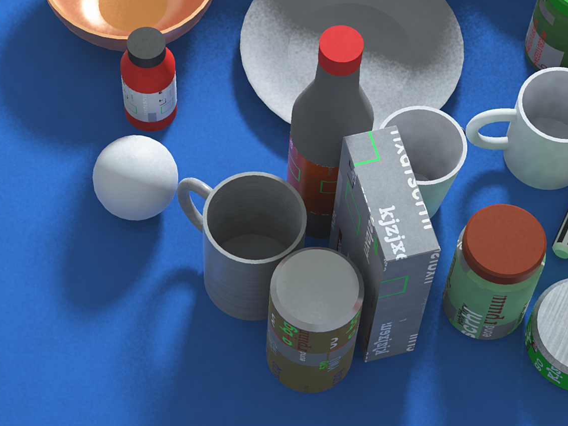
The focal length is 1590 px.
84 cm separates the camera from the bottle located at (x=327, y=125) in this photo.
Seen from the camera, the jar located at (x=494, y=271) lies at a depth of 84.3 cm.
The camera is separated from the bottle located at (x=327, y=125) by 84 cm.
